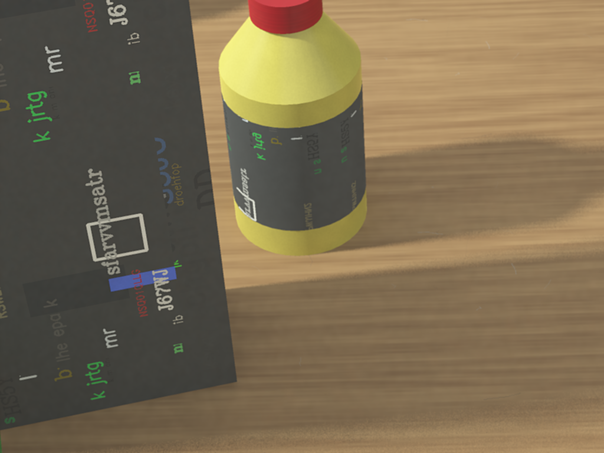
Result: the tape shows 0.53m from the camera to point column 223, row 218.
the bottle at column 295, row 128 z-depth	0.478m
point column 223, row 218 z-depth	0.53m
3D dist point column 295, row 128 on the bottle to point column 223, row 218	0.064m
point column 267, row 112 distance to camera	0.475m
